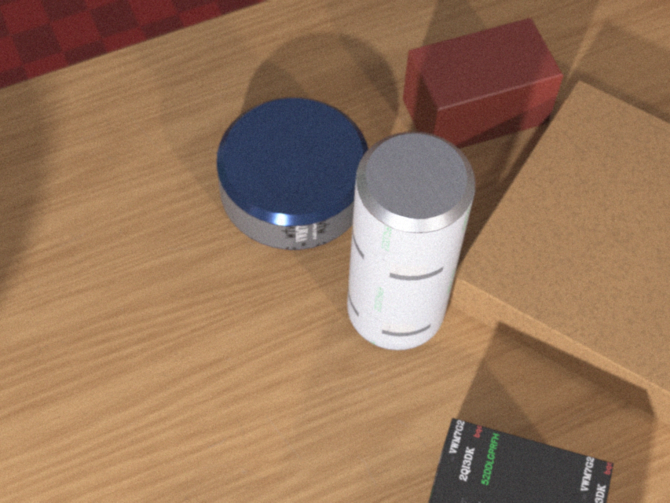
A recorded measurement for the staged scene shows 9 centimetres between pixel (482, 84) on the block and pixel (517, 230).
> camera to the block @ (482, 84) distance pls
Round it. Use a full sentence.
The depth of the block @ (482, 84) is 65 centimetres.
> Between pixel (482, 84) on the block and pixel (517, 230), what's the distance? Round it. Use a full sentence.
The 3D distance between pixel (482, 84) on the block and pixel (517, 230) comes to 9 centimetres.
